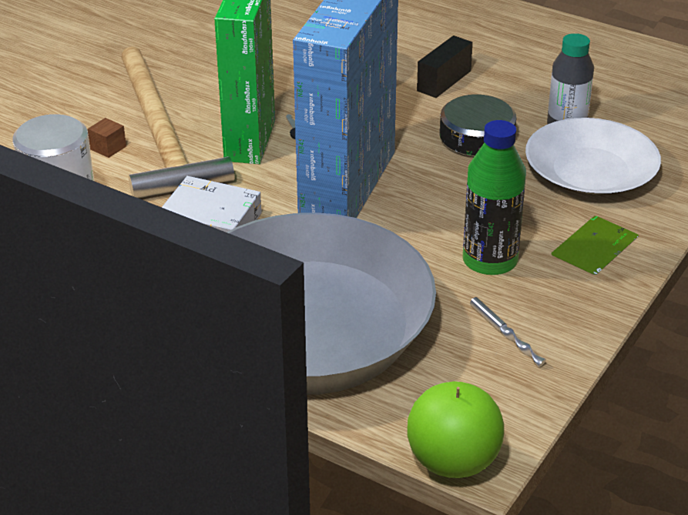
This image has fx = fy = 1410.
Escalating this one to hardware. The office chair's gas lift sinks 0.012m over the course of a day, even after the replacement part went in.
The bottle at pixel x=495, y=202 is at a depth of 1.35m.
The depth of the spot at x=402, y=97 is 1.67m.
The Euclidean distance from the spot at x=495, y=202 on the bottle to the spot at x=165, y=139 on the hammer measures 0.4m.
